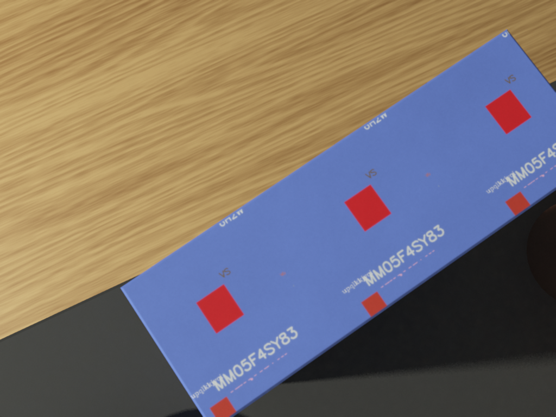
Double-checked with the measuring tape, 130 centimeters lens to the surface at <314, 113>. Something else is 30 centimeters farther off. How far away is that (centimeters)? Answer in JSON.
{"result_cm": 160}
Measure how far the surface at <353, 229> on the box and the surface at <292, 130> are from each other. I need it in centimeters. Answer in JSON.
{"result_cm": 107.5}
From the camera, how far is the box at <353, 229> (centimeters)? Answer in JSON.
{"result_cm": 23}
